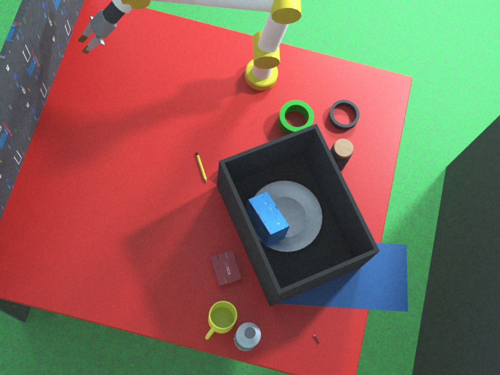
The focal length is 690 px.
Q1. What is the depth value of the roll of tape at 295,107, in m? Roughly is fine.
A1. 2.2

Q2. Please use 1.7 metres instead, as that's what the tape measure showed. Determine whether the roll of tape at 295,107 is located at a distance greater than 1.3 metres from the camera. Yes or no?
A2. yes

